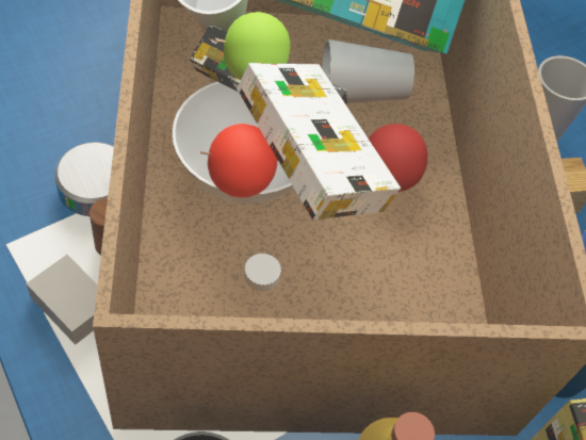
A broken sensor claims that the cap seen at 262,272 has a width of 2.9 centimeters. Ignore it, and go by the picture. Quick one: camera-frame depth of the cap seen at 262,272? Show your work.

Physical size: about 3.9 cm
Edges: (244, 272), (280, 272)
Size in the image = 280 - 244 = 36 px
Focal length: about 840 px
Distance = focal length * physical size / size in the image = 840 * 3.9 / 36 = 91.0 cm
